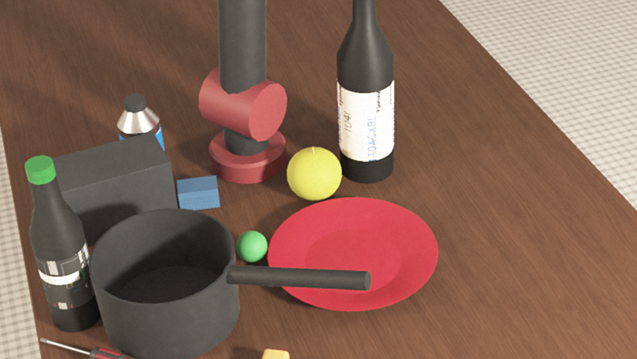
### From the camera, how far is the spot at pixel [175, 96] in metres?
1.66 m.

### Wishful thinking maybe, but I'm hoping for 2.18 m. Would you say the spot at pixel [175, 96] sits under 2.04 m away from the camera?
Yes.

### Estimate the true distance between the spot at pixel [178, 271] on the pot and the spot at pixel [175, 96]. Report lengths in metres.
0.42 m.

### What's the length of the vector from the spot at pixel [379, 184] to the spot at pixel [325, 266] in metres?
0.19 m.

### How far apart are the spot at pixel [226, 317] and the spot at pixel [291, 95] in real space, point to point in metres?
0.52 m.

